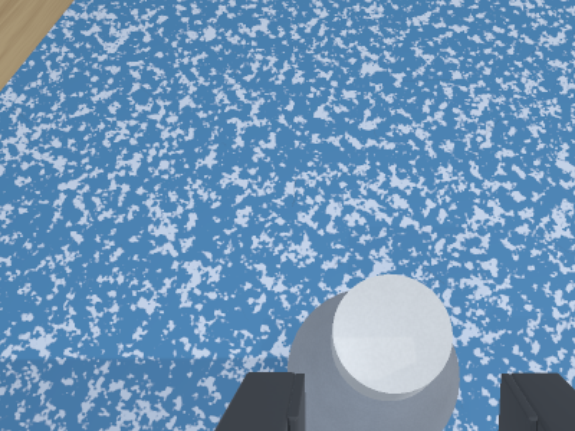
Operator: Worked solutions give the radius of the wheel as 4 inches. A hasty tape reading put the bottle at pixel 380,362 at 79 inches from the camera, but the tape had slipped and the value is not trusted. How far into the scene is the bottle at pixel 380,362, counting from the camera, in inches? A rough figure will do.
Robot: 6
